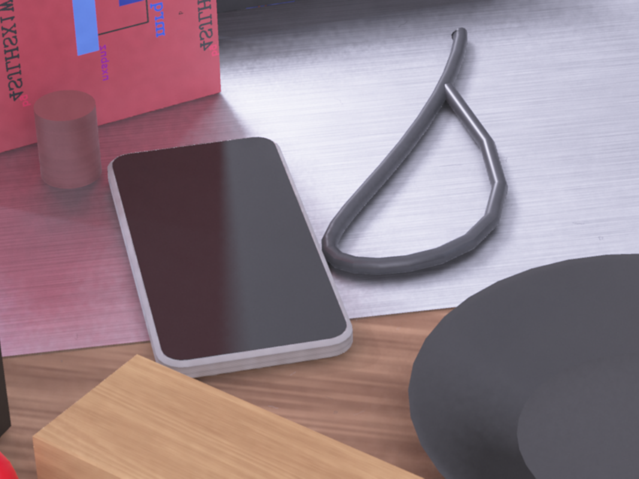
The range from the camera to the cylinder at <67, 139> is 32.3 inches.
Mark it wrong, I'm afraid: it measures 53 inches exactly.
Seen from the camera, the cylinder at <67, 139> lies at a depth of 53 inches.
